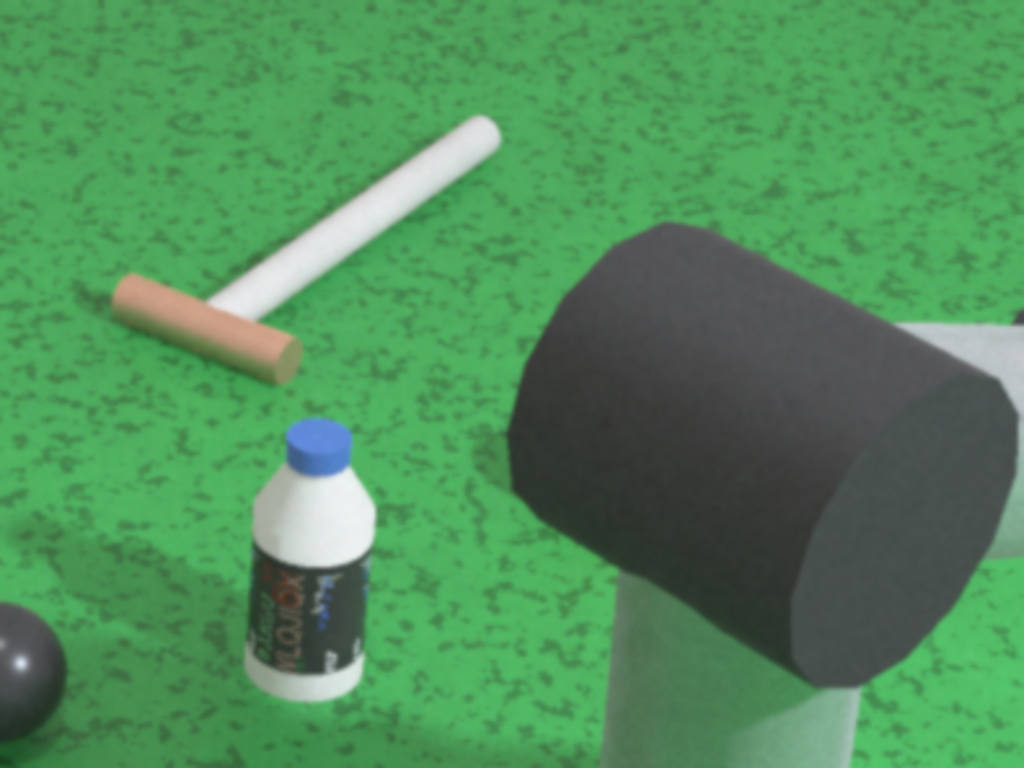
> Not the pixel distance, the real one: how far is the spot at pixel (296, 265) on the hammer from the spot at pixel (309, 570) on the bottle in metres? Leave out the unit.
0.38
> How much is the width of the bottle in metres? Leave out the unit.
0.05
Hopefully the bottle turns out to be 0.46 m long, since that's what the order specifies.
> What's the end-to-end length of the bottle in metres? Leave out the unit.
0.14
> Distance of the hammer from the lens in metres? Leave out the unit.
1.96
